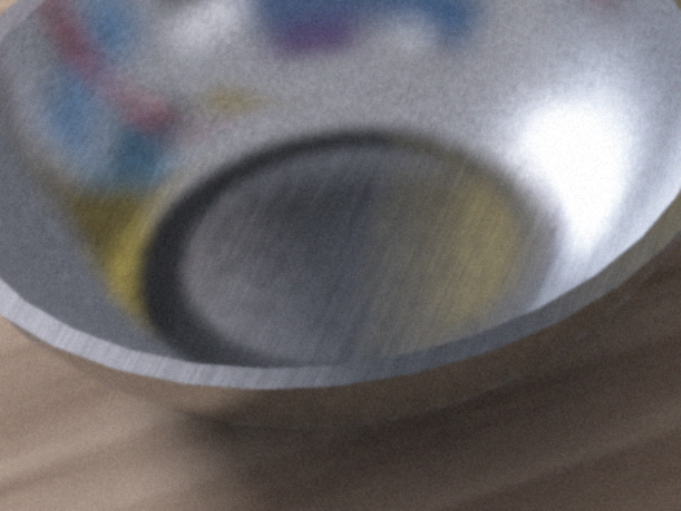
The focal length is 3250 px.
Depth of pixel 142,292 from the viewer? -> 0.364 meters.
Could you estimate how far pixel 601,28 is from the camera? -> 0.371 meters.
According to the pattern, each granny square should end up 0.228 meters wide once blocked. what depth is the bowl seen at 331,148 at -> 0.38 meters.
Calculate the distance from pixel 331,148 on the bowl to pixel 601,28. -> 0.035 meters.
